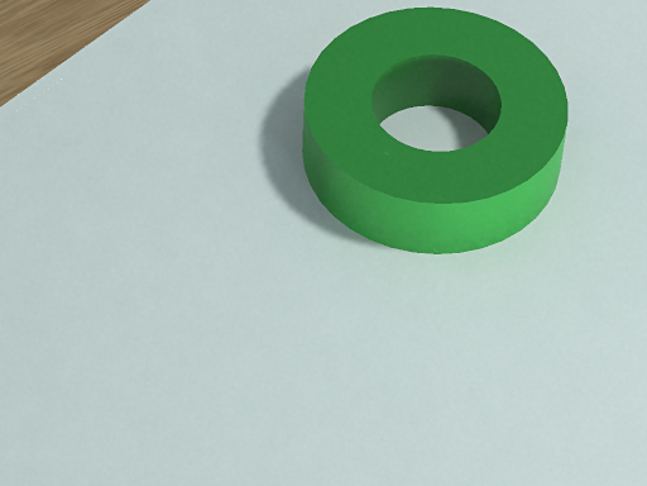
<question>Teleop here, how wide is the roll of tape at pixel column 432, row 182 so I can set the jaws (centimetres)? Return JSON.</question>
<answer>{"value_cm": 6.3}</answer>
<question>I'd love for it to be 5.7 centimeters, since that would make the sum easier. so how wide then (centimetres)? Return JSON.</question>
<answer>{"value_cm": 6.3}</answer>
